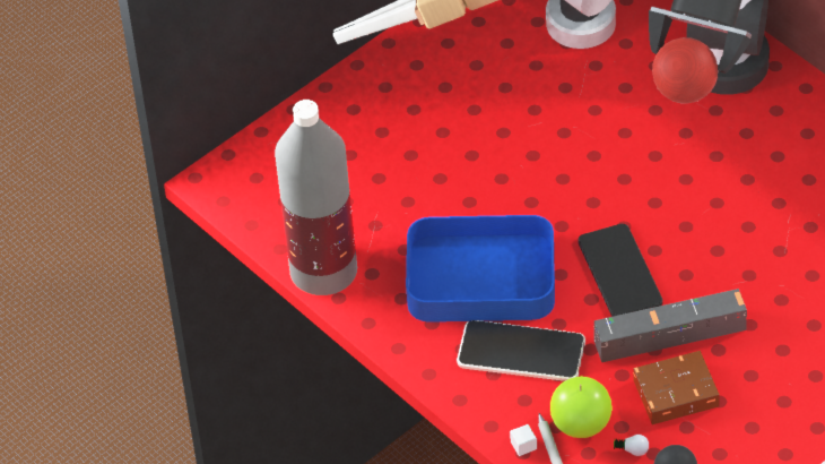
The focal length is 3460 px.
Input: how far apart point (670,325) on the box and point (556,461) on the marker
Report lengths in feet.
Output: approximately 0.8 feet
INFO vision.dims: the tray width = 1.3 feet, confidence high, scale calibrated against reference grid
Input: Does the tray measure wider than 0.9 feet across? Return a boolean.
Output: true
